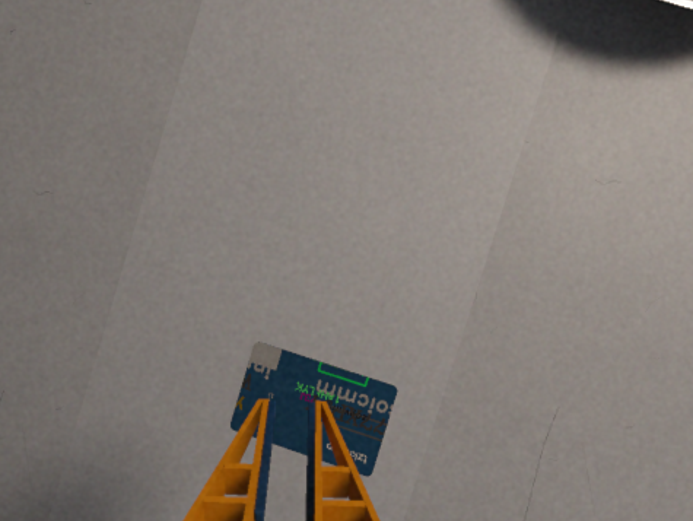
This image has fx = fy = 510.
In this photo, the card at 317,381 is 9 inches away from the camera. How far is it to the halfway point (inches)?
4.5 inches
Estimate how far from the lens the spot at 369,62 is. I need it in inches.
around 9 inches
